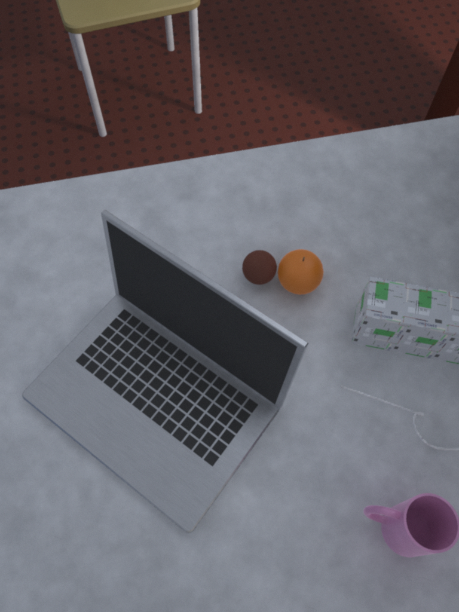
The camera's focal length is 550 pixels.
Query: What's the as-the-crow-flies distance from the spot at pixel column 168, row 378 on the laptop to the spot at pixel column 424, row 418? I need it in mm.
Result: 385 mm.
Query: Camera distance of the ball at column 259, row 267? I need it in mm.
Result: 864 mm.
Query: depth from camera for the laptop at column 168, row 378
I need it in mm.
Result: 821 mm.
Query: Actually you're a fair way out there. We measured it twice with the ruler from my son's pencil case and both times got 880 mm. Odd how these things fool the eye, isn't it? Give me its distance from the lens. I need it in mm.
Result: 880 mm.
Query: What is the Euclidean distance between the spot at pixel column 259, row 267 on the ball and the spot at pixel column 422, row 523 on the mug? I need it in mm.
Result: 465 mm.
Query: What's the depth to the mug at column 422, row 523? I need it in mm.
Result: 792 mm.
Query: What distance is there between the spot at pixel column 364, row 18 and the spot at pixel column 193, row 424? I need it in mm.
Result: 2416 mm.
